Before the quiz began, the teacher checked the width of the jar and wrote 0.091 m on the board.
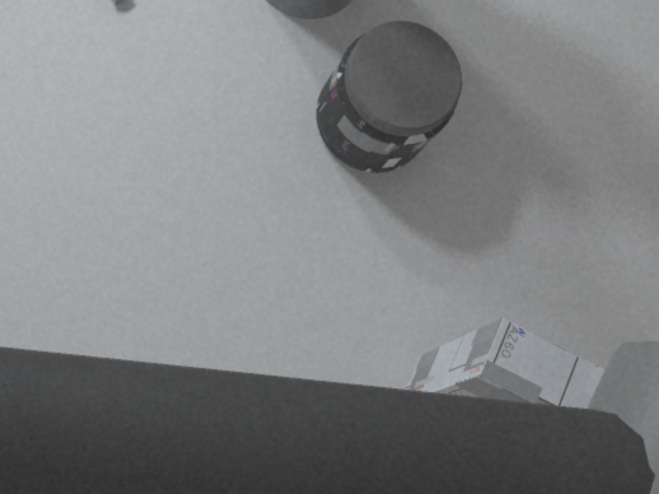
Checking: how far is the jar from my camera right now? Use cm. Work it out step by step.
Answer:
Real size ≈ 9.1 cm (given)
Opposite edges: (345, 53), (431, 139)
Size in the image = √((431 - 345)² + (139 - 53)²) = 122 px
Focal length ≈ 1260 px
Depth = focal length · real size / size in the image = 1260 · 9.1 / 122 = 94.0 cm
